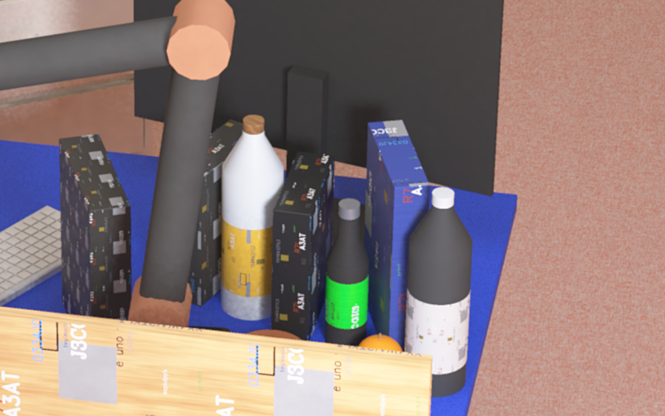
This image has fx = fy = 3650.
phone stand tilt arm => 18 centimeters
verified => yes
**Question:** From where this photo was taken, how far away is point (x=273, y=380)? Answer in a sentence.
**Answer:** Point (x=273, y=380) sits 451 centimeters from the camera.

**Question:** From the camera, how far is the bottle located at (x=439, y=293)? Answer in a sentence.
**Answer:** Seen from the camera, the bottle located at (x=439, y=293) lies at a depth of 506 centimeters.

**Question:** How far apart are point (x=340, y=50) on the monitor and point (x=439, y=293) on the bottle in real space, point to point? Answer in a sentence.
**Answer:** Measured point to point, point (x=340, y=50) on the monitor and point (x=439, y=293) on the bottle are 47 centimeters apart.

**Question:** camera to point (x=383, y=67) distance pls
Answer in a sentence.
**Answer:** Relative to the camera, point (x=383, y=67) sits at a depth of 533 centimeters.

